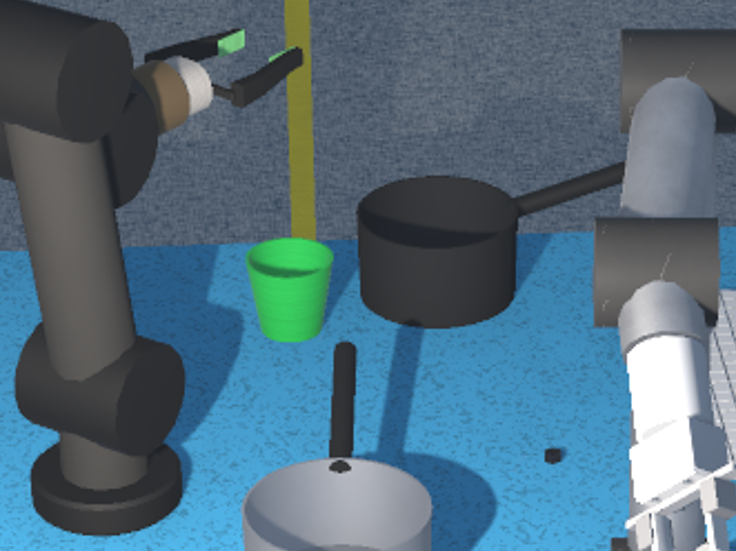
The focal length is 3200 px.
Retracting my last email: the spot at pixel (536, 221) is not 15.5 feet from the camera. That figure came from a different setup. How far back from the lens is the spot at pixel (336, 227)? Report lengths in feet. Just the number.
17.3
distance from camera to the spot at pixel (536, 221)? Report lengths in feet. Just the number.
17.3
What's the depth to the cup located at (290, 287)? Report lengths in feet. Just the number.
10.7
